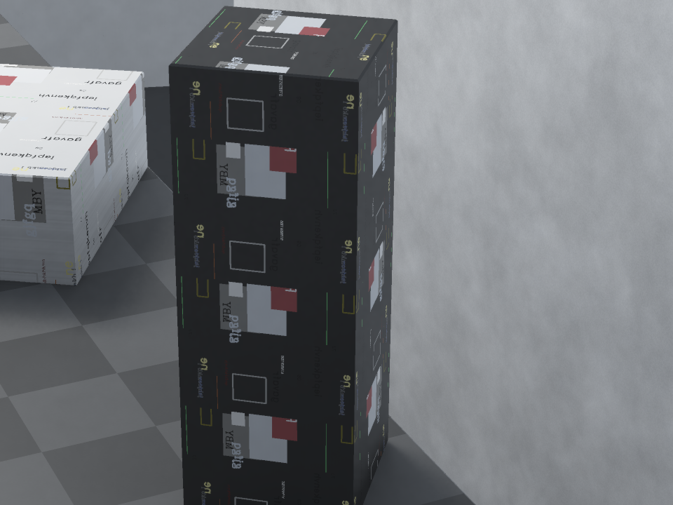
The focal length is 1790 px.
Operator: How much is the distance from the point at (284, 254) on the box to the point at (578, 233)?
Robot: 37.8 centimetres.
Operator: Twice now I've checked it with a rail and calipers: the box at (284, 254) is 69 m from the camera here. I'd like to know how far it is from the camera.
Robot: I think there's been a mix-up: it looks like 68.7 centimetres, not 69 m.
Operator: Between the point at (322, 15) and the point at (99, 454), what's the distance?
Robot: 22.1 centimetres.
